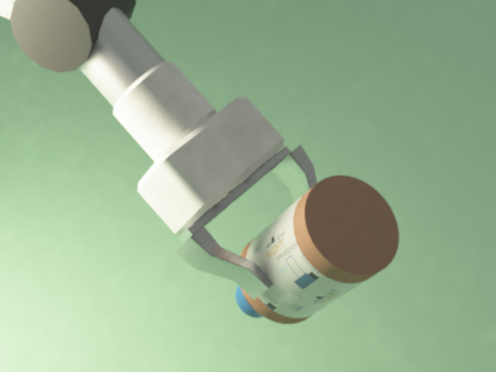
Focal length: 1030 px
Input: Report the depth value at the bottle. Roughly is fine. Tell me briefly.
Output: Estimated at 61cm.
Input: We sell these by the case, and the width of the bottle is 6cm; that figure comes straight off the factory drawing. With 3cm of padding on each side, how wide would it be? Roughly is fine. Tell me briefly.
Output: Going by the figure you gave, it's 12cm.
